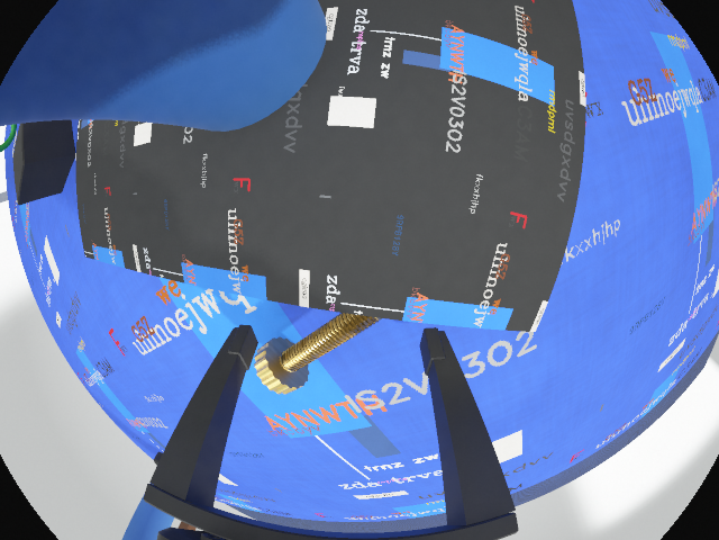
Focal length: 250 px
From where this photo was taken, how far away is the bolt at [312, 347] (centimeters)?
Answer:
8.8
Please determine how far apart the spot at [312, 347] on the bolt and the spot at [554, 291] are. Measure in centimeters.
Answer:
10.6
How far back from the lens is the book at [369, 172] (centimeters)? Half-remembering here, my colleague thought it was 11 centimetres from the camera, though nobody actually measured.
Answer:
5.4
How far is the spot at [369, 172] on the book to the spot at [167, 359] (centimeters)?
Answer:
17.4
